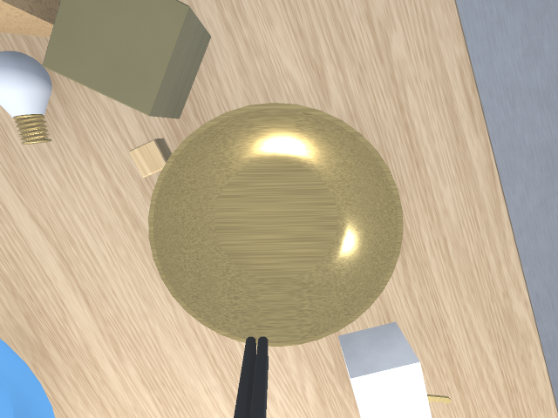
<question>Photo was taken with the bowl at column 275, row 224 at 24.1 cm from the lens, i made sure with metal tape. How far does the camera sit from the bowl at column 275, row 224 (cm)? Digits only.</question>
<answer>24.1</answer>
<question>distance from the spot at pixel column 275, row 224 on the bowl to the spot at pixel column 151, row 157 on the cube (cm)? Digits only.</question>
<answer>9.5</answer>
